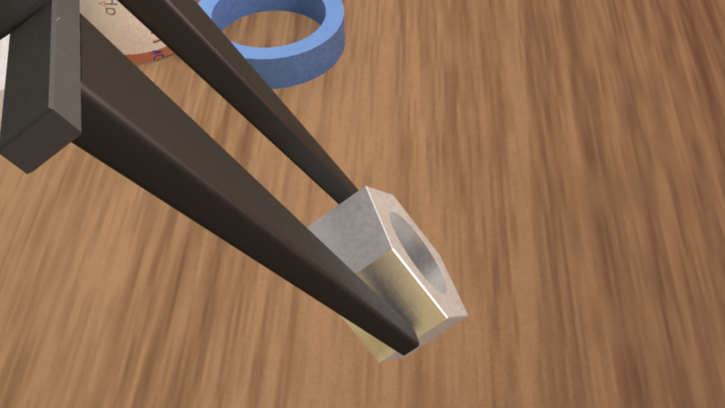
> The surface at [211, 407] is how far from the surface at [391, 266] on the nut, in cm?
26.2 cm
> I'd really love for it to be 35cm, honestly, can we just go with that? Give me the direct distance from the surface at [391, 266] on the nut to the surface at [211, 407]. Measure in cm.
26.2 cm
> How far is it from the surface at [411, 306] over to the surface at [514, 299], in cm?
28.5 cm
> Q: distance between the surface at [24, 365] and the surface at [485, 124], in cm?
30 cm
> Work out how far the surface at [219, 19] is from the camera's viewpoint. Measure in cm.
66.8 cm
